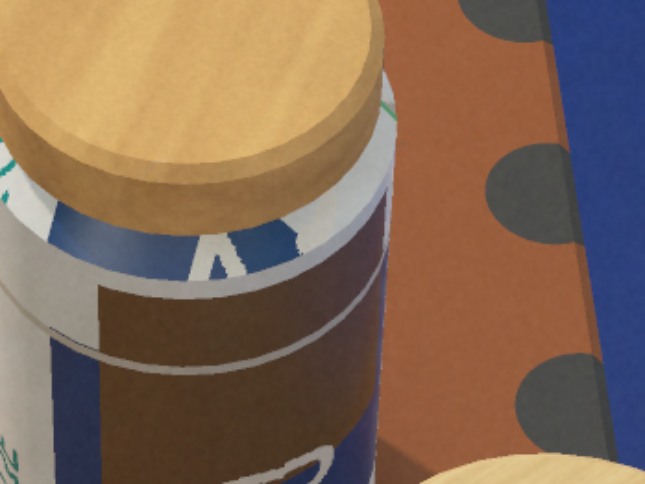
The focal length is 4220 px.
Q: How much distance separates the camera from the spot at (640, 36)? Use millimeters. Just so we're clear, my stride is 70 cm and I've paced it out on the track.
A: 1621
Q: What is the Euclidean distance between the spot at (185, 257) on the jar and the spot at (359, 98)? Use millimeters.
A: 33
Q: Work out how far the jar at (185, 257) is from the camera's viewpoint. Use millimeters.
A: 591
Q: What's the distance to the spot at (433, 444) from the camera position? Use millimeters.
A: 691
